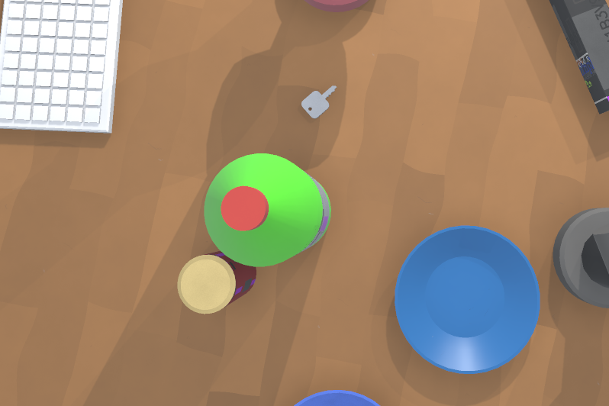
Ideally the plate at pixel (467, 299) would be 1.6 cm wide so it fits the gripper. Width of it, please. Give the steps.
Distance from the camera ~ 75.4 cm
Edges: (394, 299), (539, 299)
Size in pixels = 539 - 394 = 145 px
Focal length ~ 710 px
True size = distance from the camera * size in pixels / focal length = 75.4 * 145 / 710 = 15.4 cm
